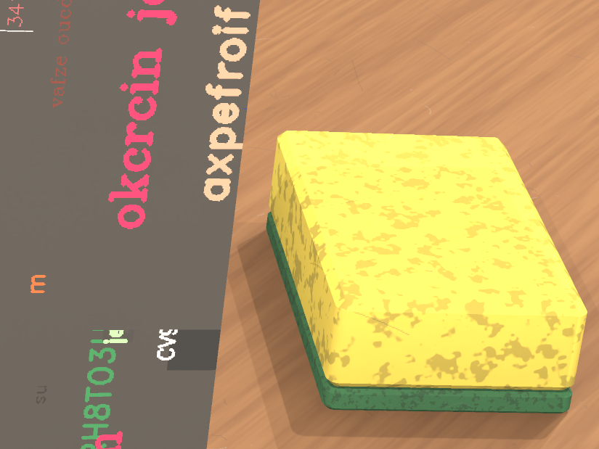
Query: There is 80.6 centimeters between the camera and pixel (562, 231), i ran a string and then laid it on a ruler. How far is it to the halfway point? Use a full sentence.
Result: Going by the figure you gave, it's 40.3 centimeters.
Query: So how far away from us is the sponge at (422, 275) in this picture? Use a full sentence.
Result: Relative to the camera, the sponge at (422, 275) sits at a depth of 70.9 centimeters.
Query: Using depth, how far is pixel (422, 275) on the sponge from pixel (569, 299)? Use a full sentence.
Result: The segment joining pixel (422, 275) on the sponge and pixel (569, 299) has a length of 3.6 centimeters.
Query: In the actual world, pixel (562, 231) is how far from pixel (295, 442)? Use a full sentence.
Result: From pixel (562, 231) to pixel (295, 442) it is 14.4 centimeters.
